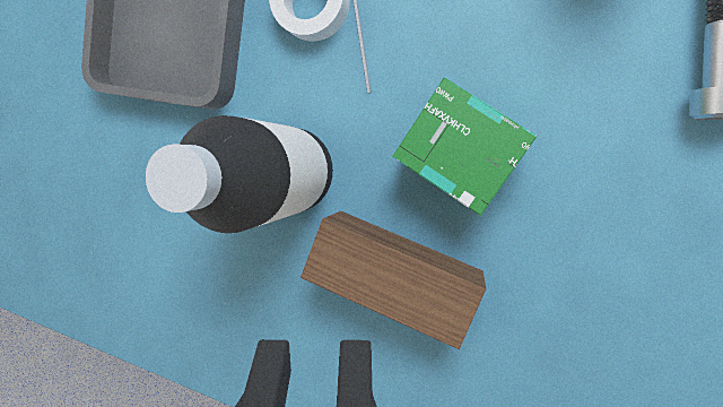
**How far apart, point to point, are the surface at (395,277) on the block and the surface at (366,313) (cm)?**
6.9 centimetres

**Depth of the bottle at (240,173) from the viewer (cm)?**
23.1 centimetres

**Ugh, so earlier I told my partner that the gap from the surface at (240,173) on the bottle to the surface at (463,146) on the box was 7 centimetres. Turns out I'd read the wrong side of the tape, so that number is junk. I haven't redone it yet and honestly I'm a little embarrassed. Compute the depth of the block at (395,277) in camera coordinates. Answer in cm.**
29.6 centimetres

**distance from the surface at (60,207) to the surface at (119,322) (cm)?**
10.8 centimetres

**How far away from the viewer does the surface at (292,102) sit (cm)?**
35 centimetres

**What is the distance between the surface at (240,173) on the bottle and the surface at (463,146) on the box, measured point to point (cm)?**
12.9 centimetres

